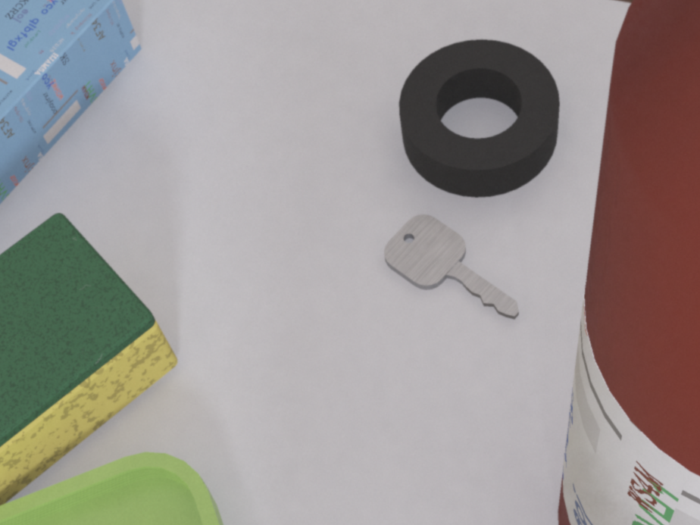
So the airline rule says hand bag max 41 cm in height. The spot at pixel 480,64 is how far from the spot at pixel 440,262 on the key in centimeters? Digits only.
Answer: 8
